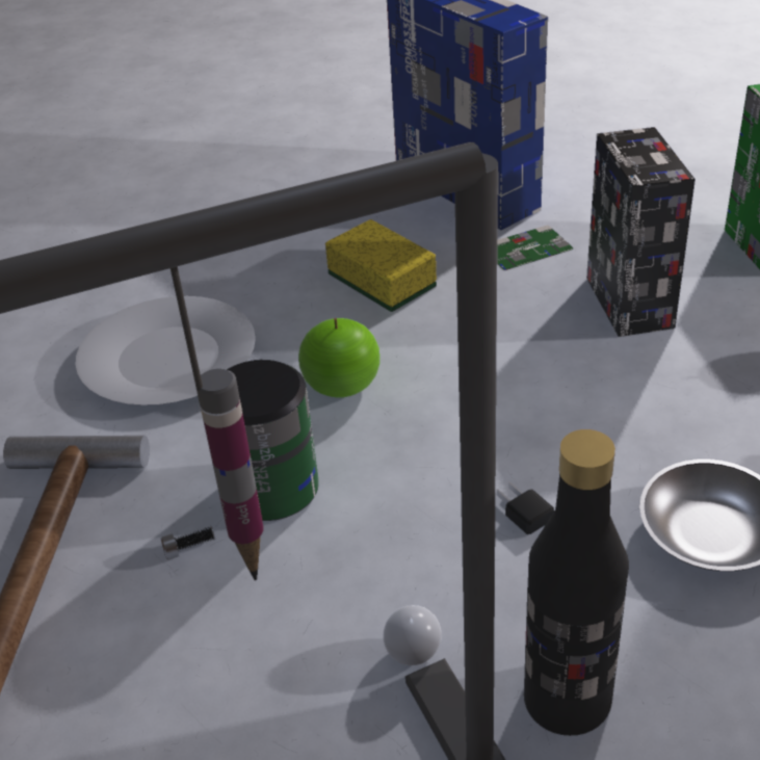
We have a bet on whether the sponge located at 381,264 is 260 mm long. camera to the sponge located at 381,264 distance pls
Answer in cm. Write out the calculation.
True size ~ 10.8 cm
Opposite edges: (336, 237), (426, 291)
Apparent size = sqrt((426 - 336)**2 + (291 - 237)**2) = 105 px
Focal length ~ 1100 px
Depth = focal length * true size / apparent size = 1100 * 10.8 / 105 = 113.1 cm
